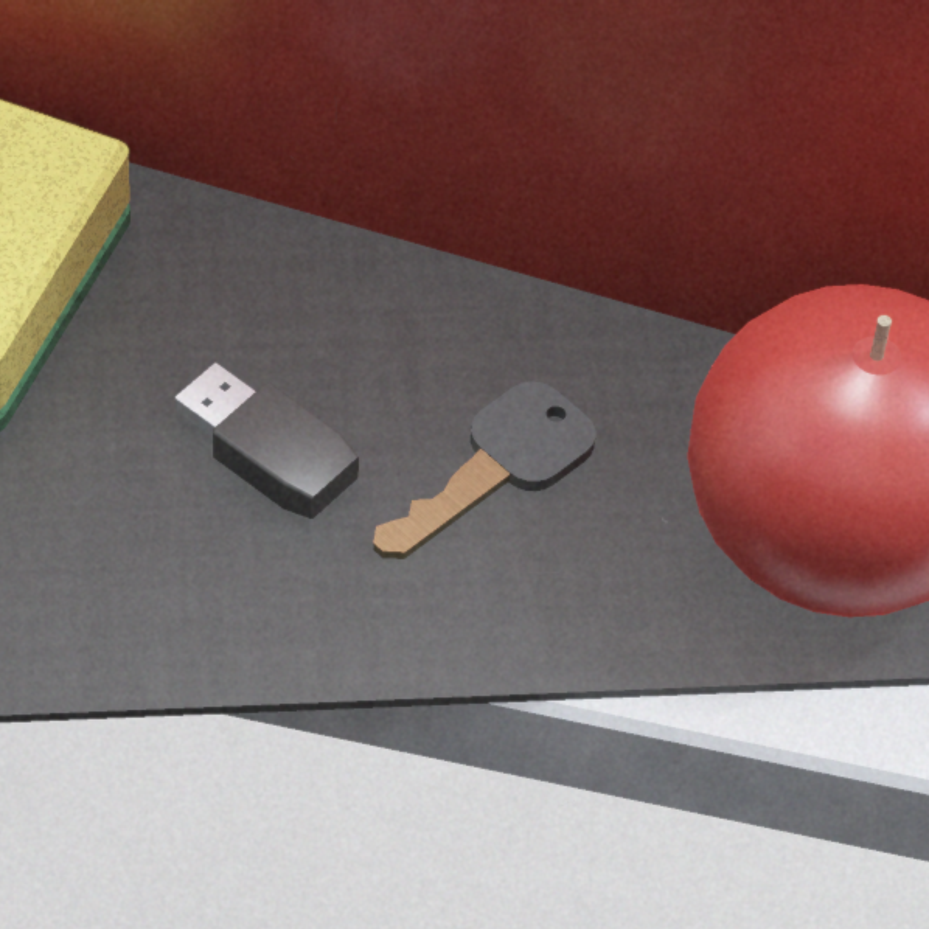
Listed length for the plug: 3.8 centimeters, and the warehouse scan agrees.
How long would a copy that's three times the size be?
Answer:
11.4 centimeters
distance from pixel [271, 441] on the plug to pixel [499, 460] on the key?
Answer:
4.5 centimeters
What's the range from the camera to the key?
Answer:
73.2 centimeters
